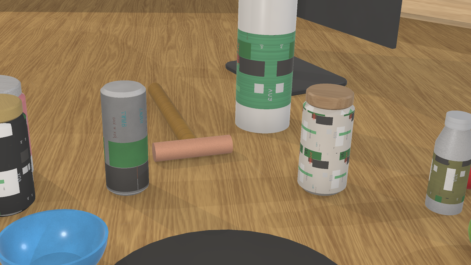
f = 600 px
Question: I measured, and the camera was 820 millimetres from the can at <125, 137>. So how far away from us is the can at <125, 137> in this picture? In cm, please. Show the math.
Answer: Distance from the camera ~ 82.0 cm (your figure)
There's nothing to calculate: the depth is 82.0 cm.
